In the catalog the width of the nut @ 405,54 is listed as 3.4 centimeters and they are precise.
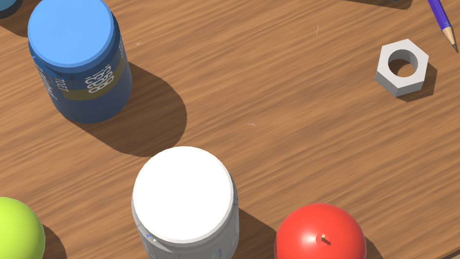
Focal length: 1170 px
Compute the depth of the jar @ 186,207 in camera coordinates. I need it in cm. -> 70.4
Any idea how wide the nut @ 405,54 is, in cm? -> 3.4
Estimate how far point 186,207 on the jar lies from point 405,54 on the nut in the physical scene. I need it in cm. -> 22.4
